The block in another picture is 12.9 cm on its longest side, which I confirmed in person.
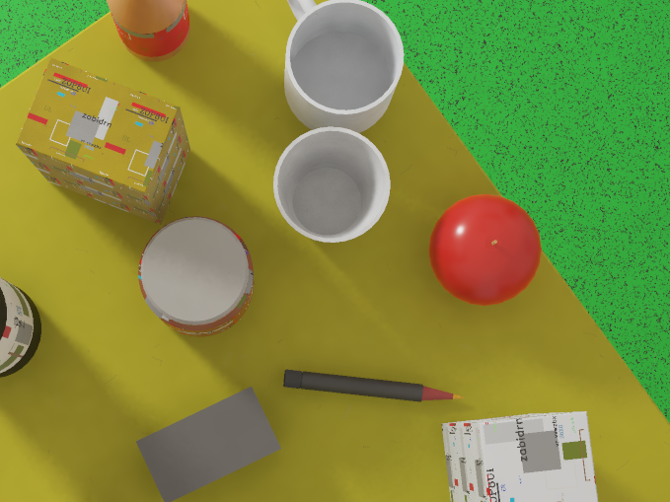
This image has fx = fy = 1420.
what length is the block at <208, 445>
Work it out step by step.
Depth: about 105.3 cm
Opposite edges: (151, 472), (266, 417)
Span in pixels = sqrt((266 - 151)^2 + (472 - 417)^2) = 127 px
Actual span = depth * span in pixels / focal length = 105.3 * 127 / 1420 = 9.4 cm
